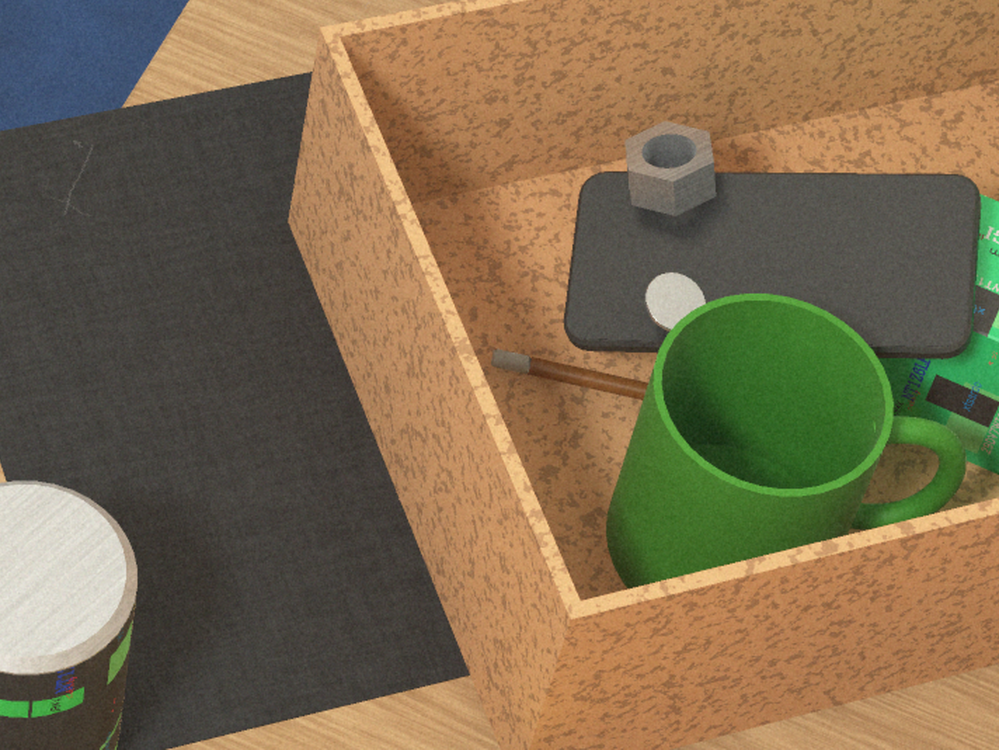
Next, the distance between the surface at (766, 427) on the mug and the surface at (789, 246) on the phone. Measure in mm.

70 mm

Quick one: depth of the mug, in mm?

1341 mm

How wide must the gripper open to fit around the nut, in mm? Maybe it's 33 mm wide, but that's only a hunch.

32 mm

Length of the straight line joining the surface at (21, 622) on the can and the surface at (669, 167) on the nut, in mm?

338 mm

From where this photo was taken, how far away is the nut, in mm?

1356 mm

